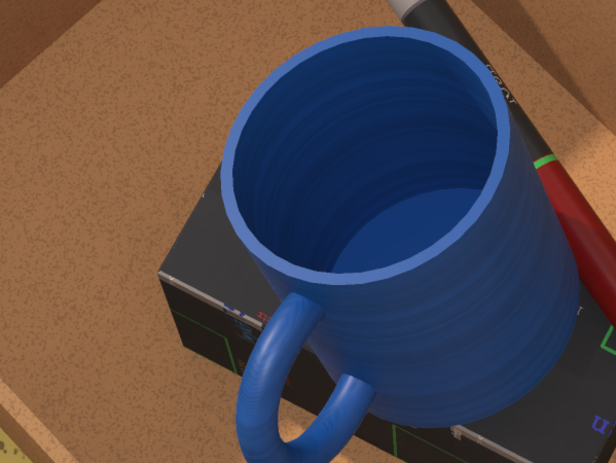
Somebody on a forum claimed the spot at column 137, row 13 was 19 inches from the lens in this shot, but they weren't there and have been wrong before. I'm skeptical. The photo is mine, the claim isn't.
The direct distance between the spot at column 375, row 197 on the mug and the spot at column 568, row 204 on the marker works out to 2 inches.
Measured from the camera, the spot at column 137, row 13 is 31 inches away.
